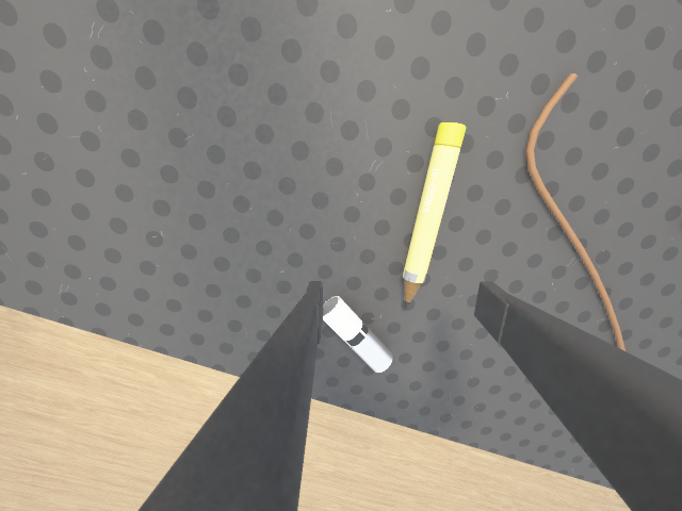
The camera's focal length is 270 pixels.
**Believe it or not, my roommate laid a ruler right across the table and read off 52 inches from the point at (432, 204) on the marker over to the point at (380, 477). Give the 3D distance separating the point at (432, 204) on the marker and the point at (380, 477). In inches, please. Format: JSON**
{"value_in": 52}

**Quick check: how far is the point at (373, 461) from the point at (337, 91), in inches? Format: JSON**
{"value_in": 50.3}

